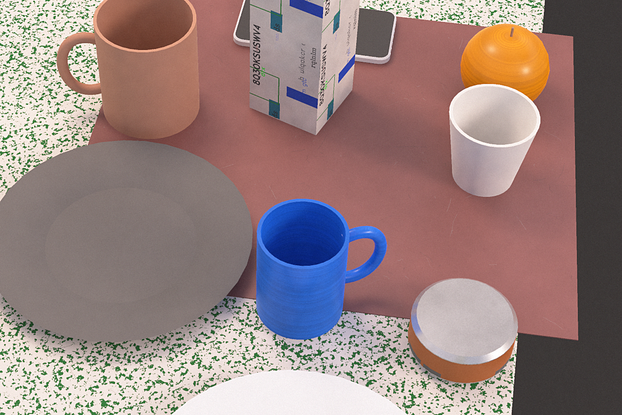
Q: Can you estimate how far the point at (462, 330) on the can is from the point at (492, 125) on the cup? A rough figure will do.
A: 0.24 m
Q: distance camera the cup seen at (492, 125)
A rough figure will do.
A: 1.14 m
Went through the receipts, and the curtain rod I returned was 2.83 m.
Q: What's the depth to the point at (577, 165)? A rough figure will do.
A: 2.46 m
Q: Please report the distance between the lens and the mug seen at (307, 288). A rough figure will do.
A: 0.96 m
